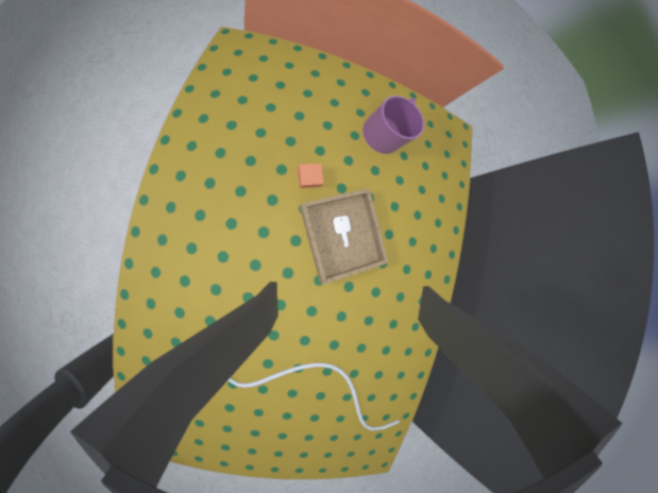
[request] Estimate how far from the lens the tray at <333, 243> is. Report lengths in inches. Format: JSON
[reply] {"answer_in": 16.8}
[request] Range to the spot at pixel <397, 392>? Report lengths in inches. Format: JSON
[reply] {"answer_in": 18.4}
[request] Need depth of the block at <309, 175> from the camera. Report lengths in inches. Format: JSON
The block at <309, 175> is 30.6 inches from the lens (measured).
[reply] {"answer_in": 30.6}
